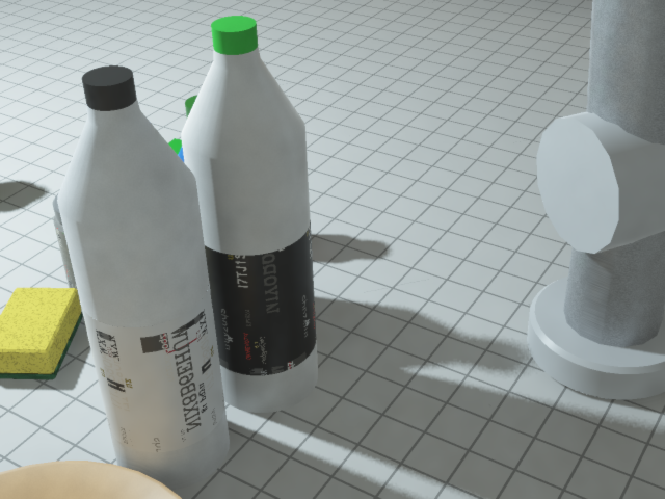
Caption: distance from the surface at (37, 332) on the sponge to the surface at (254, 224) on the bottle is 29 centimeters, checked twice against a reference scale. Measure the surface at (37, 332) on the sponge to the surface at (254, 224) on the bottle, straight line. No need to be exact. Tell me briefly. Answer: 29 centimeters
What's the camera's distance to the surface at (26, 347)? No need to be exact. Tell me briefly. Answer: That's 88 centimeters.
